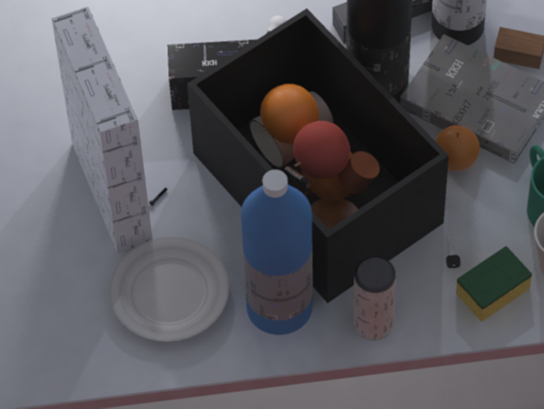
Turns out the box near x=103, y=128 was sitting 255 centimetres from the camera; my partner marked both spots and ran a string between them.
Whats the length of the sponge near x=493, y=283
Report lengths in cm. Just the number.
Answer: 8
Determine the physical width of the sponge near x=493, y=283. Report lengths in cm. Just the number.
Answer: 5
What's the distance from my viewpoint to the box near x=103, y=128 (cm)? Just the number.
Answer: 255
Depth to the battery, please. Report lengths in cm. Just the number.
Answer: 273
